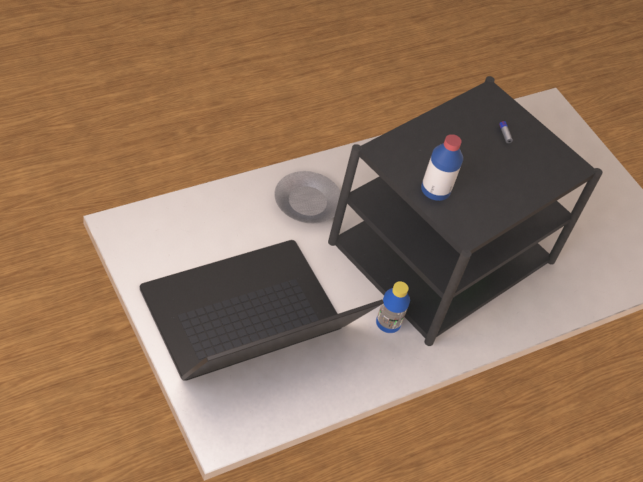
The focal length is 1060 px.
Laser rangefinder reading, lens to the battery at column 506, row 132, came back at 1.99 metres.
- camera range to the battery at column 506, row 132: 1.99 metres
